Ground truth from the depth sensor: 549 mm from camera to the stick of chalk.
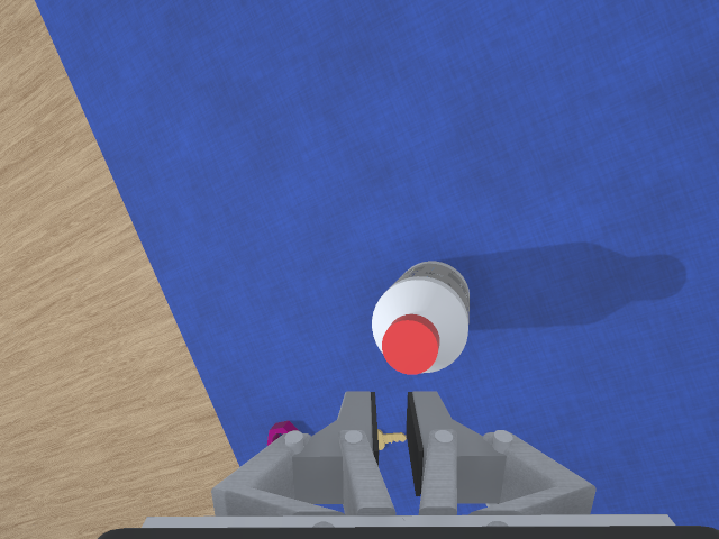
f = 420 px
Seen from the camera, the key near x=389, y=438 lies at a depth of 368 mm.
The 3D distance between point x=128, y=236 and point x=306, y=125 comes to 1457 mm.
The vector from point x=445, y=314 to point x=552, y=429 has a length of 173 mm.
